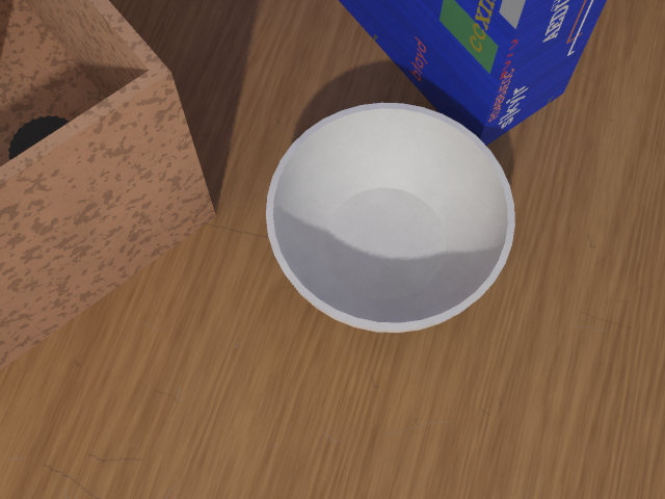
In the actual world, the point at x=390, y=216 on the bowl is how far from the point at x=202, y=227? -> Looks like 3.5 inches.
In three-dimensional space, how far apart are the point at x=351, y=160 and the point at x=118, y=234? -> approx 4.4 inches
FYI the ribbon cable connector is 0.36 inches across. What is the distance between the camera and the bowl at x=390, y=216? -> Roughly 15.5 inches.
